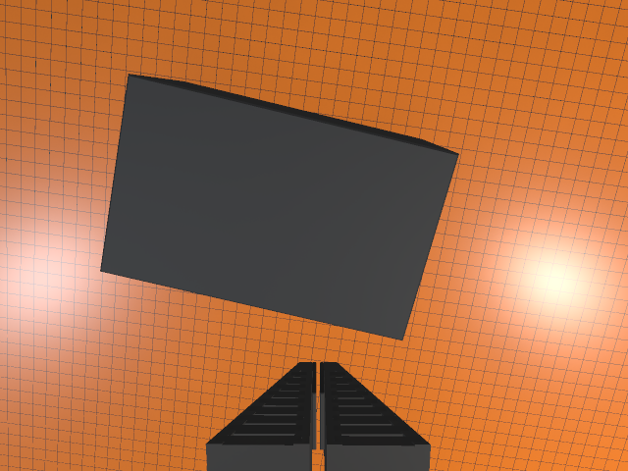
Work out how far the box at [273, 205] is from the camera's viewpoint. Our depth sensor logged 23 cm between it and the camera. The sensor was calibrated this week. 23 cm
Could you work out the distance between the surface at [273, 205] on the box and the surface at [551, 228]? 18.5 cm
